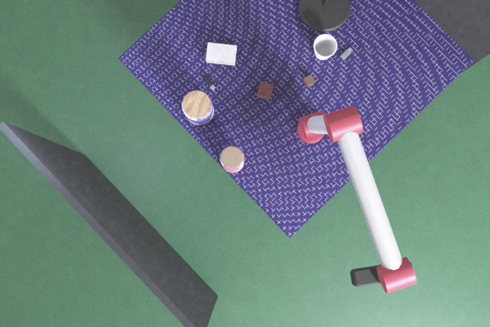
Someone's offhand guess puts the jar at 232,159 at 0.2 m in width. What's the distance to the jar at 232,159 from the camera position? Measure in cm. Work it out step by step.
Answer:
Real size ≈ 6.5 cm
Edge pixels: (220, 159), (243, 159)
Size in the image = 243 − 220 = 23 px
Focal length ≈ 730 px
Depth = focal length × real size / size in the image = 730 × 6.5 / 23 = 206.3 cm
